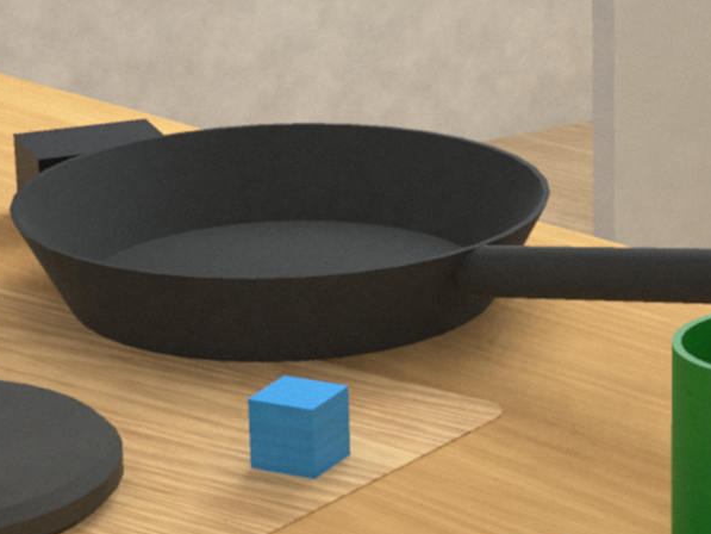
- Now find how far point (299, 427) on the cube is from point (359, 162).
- 32.9 centimeters
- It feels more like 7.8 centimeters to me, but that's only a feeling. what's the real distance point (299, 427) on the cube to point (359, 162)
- 32.9 centimeters
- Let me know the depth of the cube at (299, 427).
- 117.1 centimeters
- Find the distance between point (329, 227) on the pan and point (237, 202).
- 4.7 centimeters
